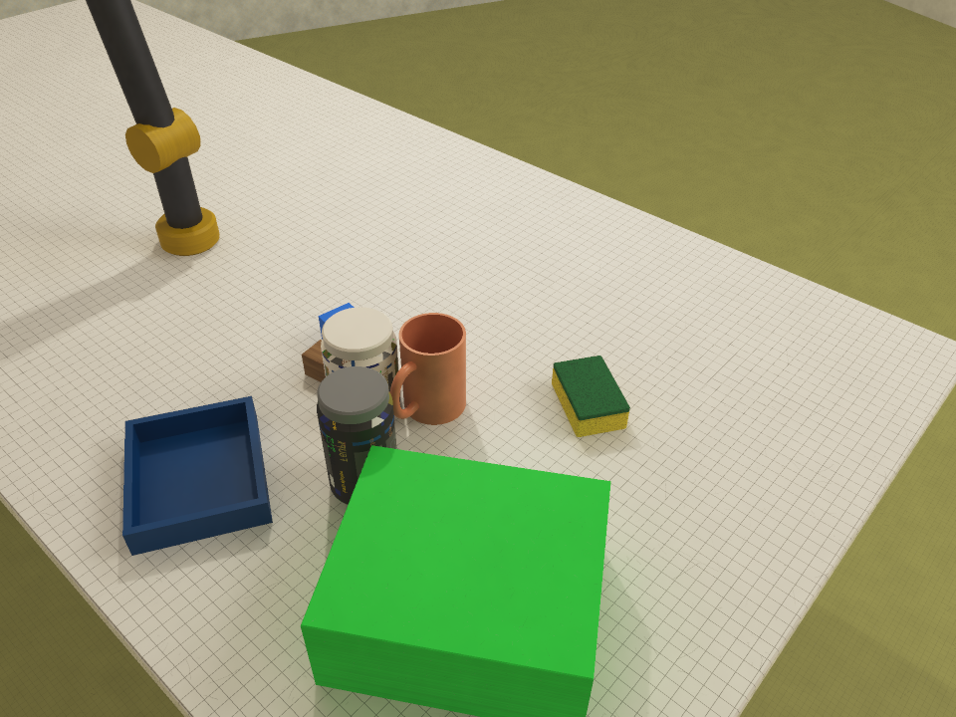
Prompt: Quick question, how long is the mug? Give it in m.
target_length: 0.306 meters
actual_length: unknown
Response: 0.117

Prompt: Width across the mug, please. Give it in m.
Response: 0.069

